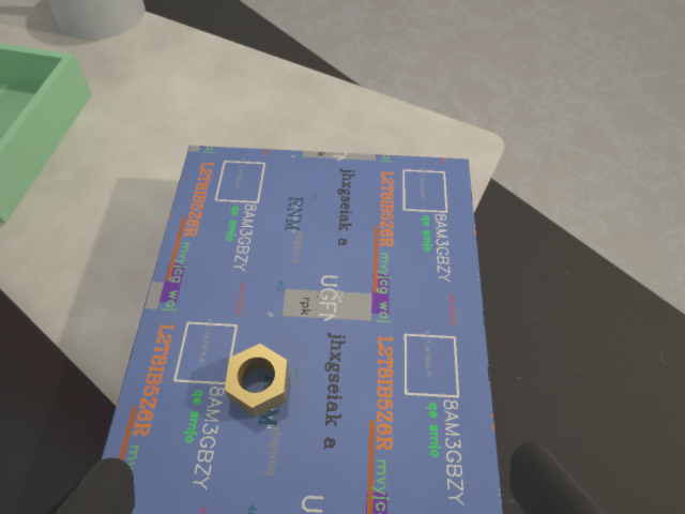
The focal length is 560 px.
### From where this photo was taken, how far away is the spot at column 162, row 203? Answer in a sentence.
The depth is 36 centimeters.

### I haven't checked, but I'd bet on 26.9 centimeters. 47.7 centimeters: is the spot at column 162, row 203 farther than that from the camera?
no

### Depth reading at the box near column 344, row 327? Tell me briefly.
Around 27.2 centimeters.

